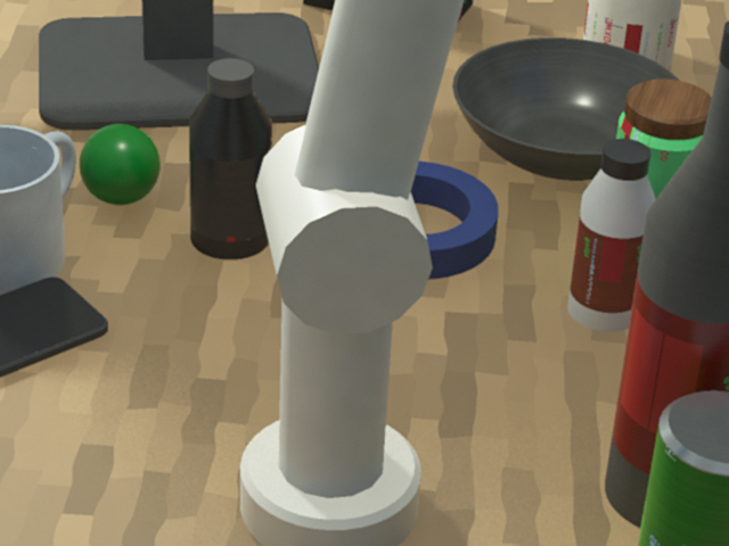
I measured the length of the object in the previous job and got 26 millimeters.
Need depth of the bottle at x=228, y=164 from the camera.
1201 millimeters.
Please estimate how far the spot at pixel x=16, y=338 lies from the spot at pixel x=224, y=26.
443 millimeters.
